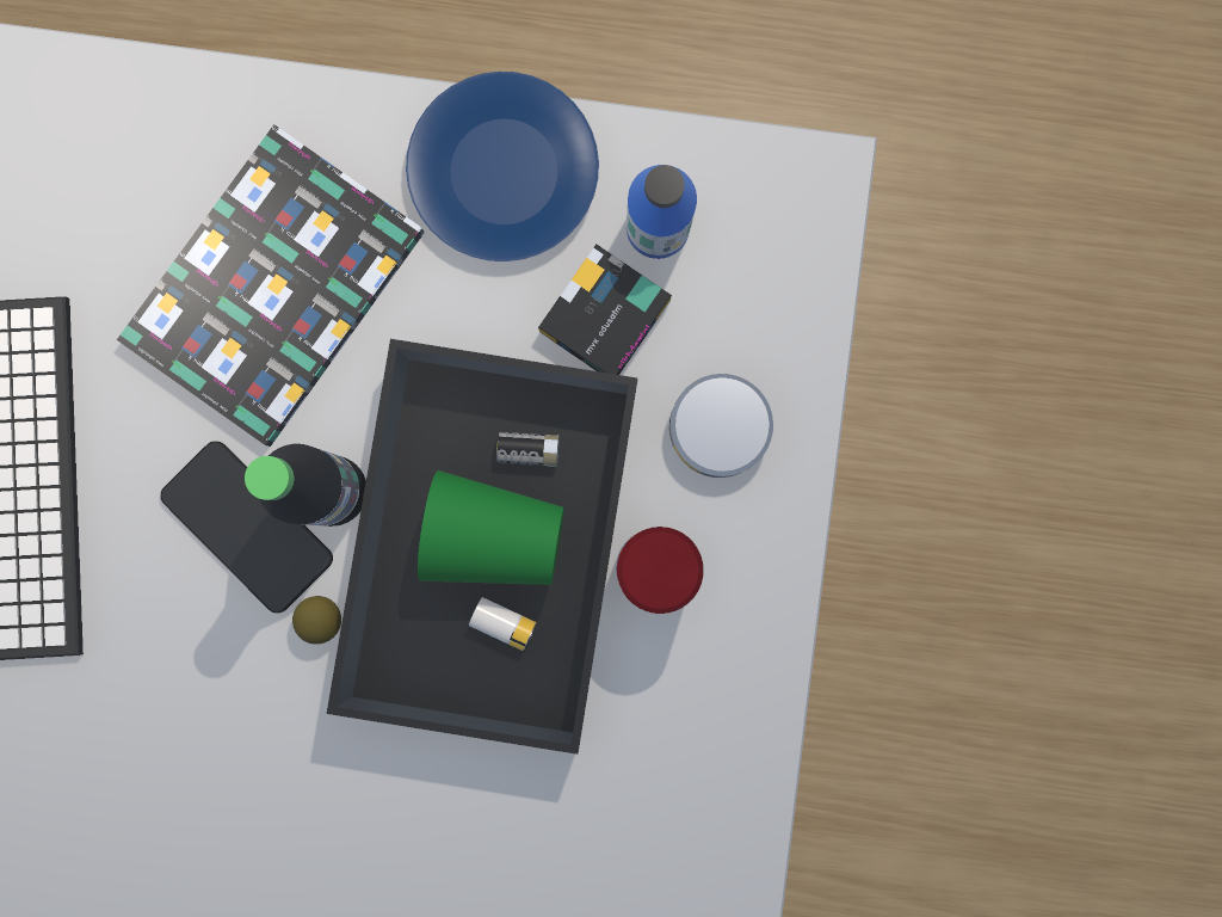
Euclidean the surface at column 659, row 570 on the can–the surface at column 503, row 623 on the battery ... 16.2 cm
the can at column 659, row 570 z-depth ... 107.5 cm
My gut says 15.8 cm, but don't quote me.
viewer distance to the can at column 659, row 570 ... 107.5 cm
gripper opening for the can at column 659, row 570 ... 6.5 cm
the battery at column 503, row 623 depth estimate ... 116.5 cm
